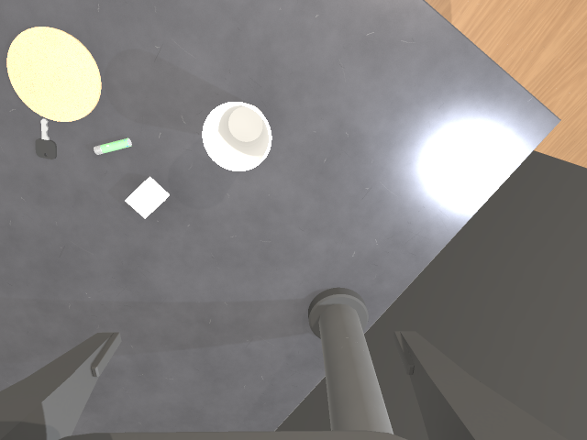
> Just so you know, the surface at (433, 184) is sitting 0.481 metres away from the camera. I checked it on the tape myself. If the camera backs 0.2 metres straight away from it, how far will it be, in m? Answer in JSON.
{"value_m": 0.681}
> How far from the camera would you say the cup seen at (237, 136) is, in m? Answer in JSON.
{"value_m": 0.445}
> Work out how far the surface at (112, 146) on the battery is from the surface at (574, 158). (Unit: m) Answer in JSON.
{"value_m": 1.316}
